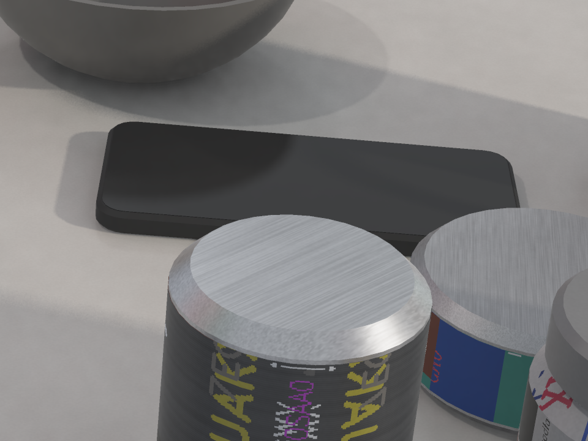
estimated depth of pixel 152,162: 707 millimeters
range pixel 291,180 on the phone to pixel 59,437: 164 millimeters
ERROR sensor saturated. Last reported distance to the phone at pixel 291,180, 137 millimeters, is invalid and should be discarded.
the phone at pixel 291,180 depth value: 705 millimeters
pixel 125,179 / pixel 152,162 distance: 16 millimeters
